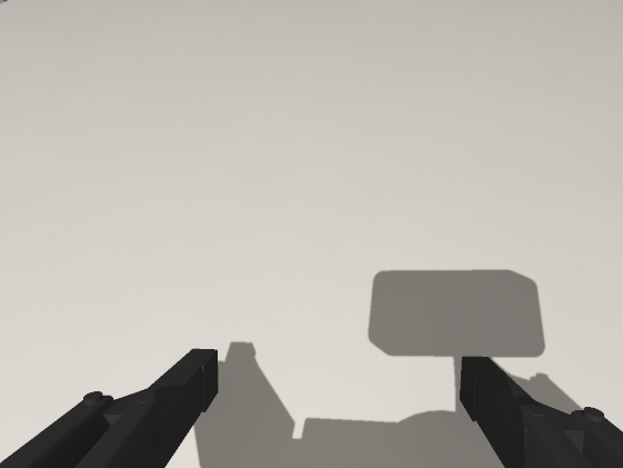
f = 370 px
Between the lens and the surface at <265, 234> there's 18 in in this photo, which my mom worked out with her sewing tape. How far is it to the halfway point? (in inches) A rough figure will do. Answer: 9 in
